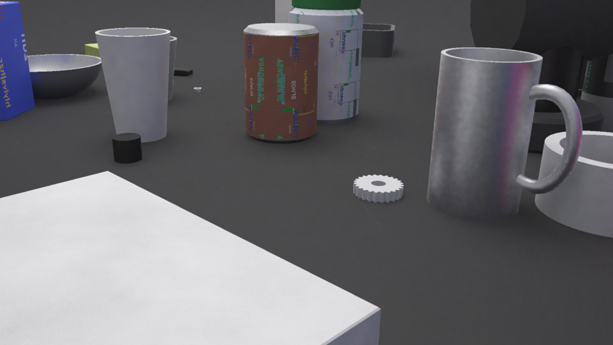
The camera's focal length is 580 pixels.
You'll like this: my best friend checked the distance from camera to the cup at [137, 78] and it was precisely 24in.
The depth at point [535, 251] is 16.3in.
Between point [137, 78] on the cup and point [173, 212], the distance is 11.2in.
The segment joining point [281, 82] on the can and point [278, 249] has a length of 10.1in.
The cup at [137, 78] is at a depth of 24in.
